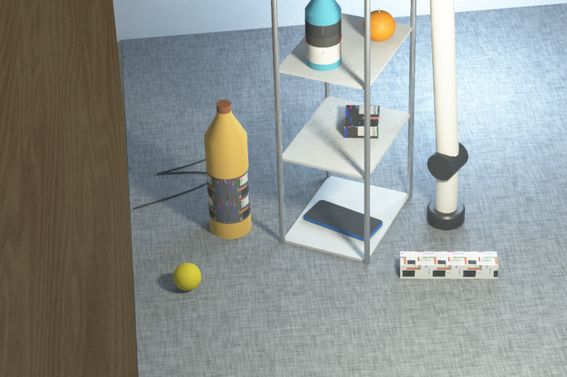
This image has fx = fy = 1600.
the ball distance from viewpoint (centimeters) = 320
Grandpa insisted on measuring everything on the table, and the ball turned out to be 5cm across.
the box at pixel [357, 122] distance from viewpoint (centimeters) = 298
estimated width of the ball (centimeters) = 5
